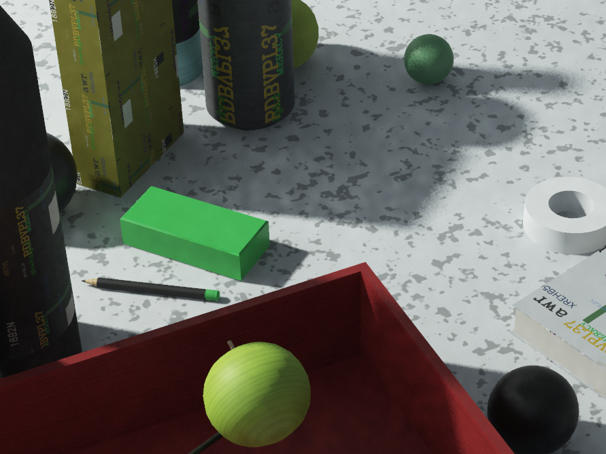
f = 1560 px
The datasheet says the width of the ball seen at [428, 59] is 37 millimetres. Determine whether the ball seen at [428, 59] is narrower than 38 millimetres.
yes
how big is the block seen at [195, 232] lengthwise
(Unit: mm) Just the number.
97
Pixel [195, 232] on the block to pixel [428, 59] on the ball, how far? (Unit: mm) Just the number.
257
